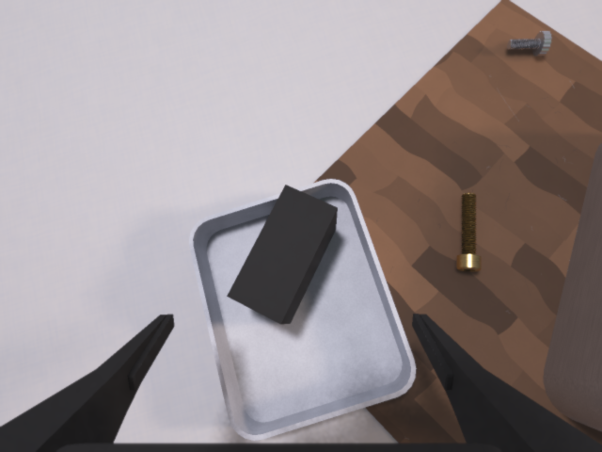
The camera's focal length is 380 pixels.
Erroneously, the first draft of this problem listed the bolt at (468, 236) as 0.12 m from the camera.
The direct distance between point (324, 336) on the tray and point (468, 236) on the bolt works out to 0.1 m.
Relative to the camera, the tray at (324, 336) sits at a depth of 0.21 m.
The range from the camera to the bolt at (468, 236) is 0.21 m.
